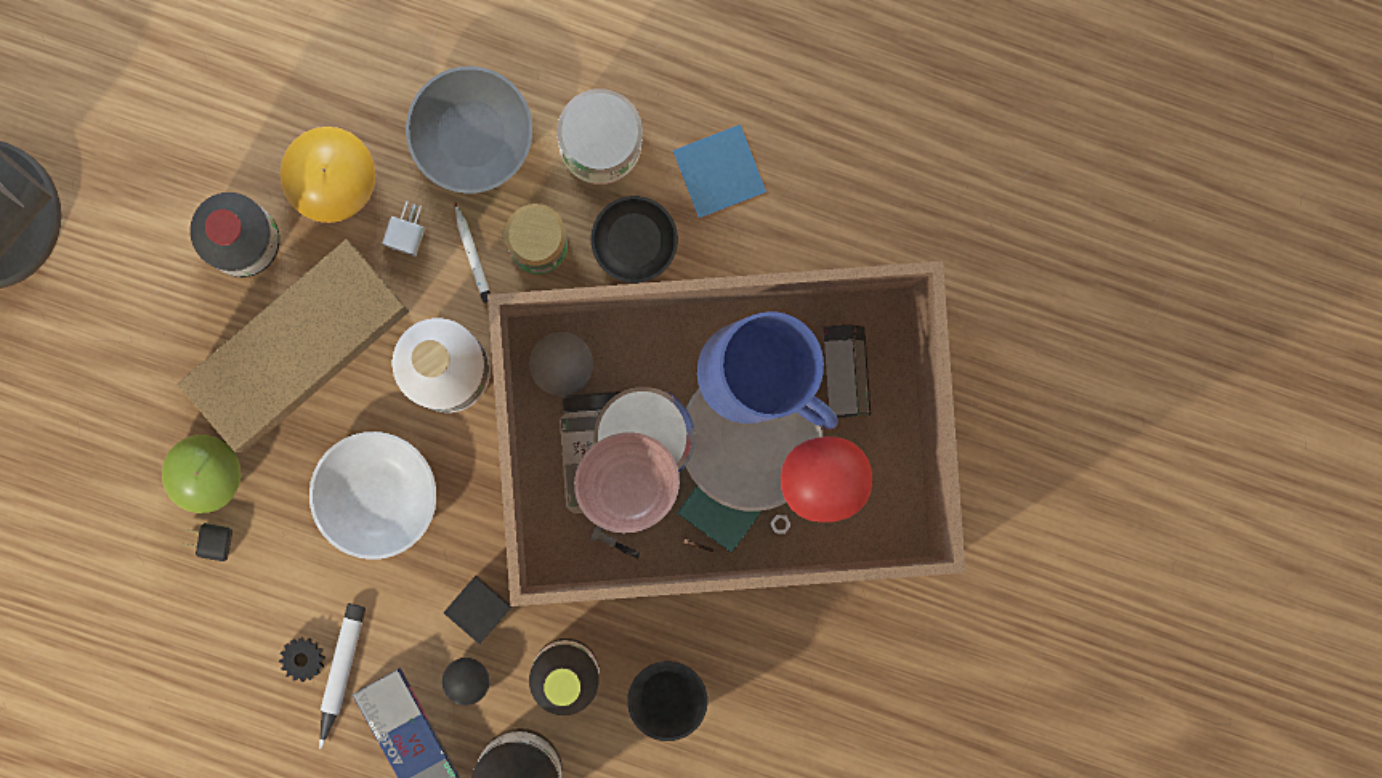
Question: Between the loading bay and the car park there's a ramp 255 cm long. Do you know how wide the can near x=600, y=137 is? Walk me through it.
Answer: Distance from the camera ~ 287.2 cm
Edge pixels: (558, 136), (642, 136)
Apparent size = 642 - 558 = 84 px
Focal length ~ 3320 px
Physical size = distance from the camera * apparent size / focal length = 287.2 * 84 / 3320 = 7.3 cm
